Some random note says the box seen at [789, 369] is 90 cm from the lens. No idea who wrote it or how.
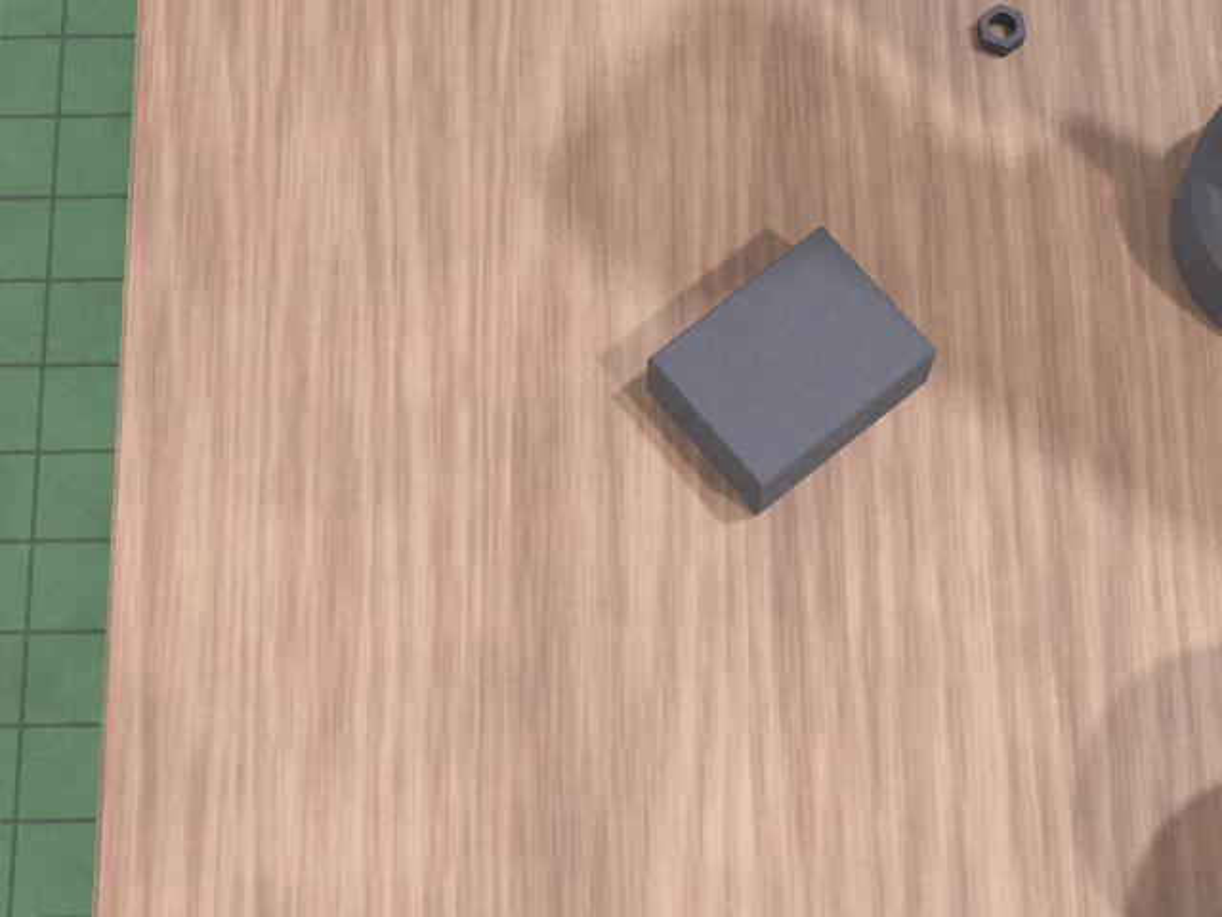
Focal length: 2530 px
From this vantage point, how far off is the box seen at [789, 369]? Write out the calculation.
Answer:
Actual size: about 6.7 cm
Endpoints: (693, 444), (883, 294)
Size in the image = sqrt((883 - 693)^2 + (444 - 294)^2) = 242 px
Distance from the camera = focal length * actual size / size in the image = 2530 * 6.7 / 242 = 70.0 cm
